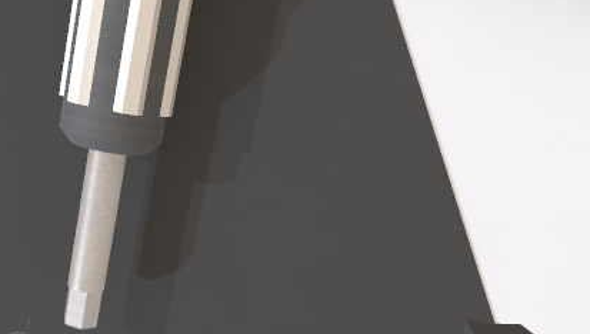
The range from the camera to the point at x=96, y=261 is 20 cm.
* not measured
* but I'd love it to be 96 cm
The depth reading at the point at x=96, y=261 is 20 cm.
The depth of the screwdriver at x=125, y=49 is 18 cm.
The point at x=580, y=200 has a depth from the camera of 19 cm.
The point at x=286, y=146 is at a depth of 20 cm.
